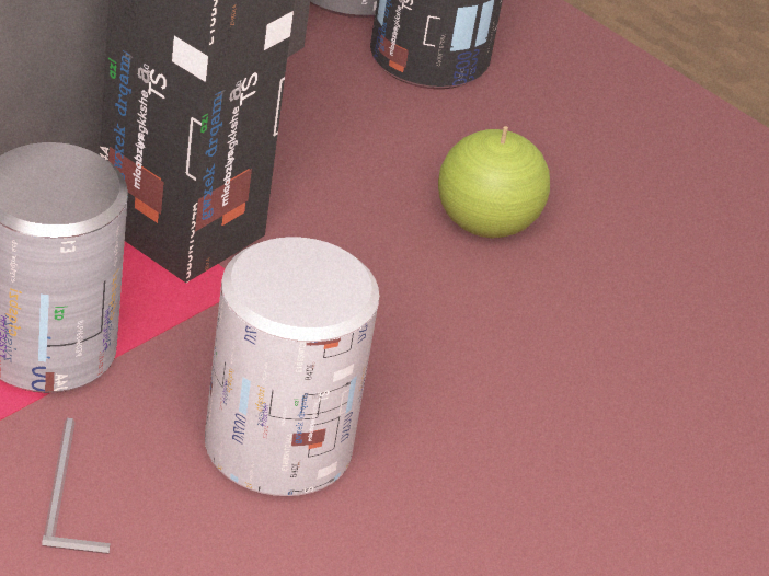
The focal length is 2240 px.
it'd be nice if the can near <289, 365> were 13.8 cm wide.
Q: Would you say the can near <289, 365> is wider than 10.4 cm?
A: Nope.
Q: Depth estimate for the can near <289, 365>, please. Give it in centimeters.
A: 103.5 cm.
